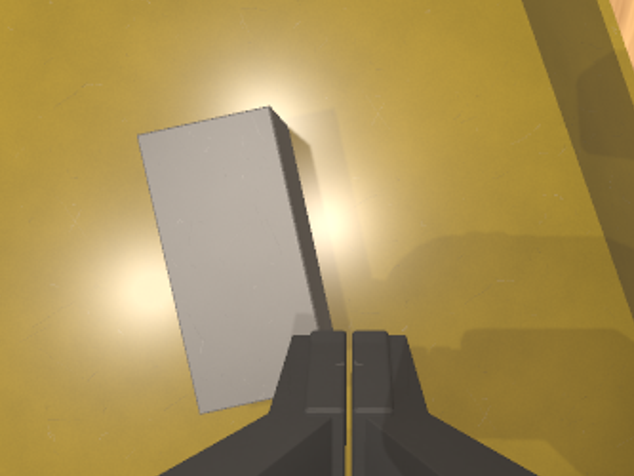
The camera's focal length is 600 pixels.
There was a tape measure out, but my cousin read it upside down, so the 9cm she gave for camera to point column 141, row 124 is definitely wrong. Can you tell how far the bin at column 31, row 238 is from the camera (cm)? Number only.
22

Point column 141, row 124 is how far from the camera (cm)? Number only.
21.6

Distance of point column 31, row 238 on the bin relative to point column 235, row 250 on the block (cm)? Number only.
9

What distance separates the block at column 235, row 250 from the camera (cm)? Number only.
17.2

